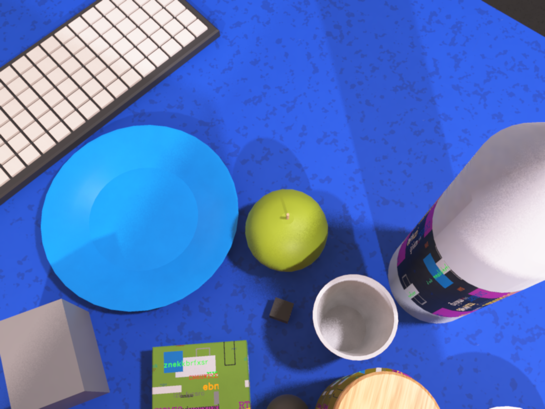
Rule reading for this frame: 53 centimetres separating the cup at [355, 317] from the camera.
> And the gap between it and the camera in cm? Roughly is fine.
53 centimetres, going by the figure you gave.
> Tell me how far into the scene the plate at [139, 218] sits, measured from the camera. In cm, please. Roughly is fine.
That's 56 centimetres.
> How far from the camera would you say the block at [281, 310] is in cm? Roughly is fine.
52 centimetres from the camera.
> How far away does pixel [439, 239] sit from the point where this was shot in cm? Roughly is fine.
38 centimetres.
